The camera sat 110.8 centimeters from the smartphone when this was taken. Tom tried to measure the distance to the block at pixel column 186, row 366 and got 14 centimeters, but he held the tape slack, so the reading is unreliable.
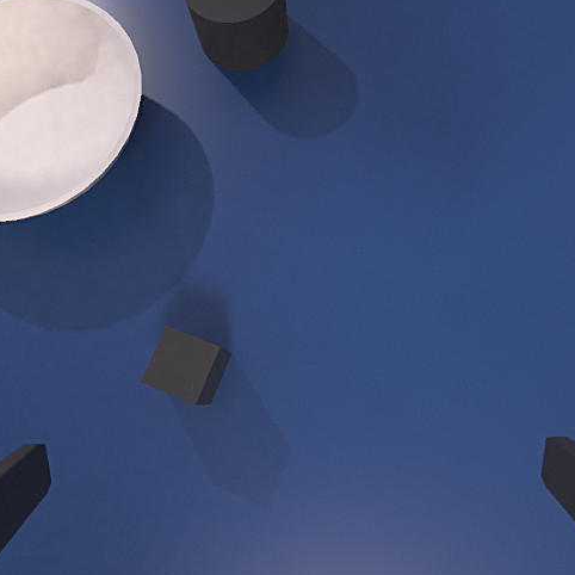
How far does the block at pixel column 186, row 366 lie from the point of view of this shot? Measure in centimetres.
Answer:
15.4
